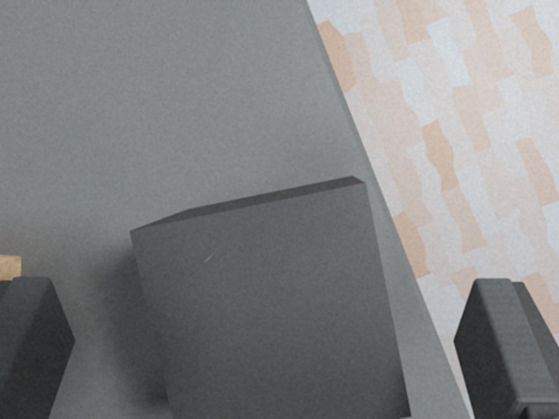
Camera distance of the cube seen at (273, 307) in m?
0.12
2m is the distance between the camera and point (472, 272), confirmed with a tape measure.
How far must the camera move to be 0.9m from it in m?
1.1
